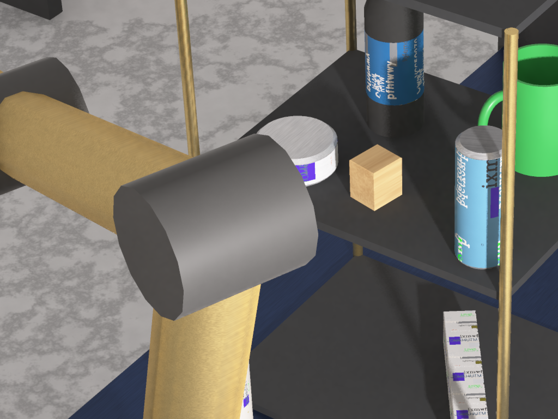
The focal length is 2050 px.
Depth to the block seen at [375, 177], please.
Roughly 2 meters
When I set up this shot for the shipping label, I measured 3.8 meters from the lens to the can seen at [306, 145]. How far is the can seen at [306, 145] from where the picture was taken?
3.8 meters
